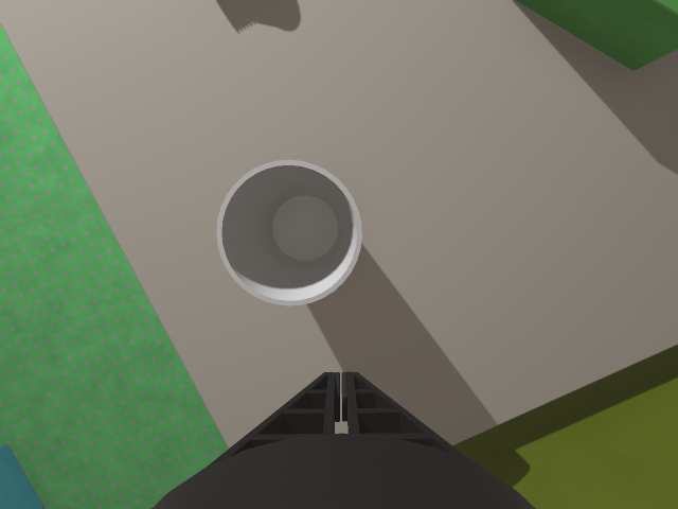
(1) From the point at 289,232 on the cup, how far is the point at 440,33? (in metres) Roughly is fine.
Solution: 0.19
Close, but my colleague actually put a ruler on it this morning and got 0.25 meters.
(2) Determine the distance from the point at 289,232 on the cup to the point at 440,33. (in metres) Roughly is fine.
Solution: 0.25
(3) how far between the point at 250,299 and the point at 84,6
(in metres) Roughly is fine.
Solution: 0.34
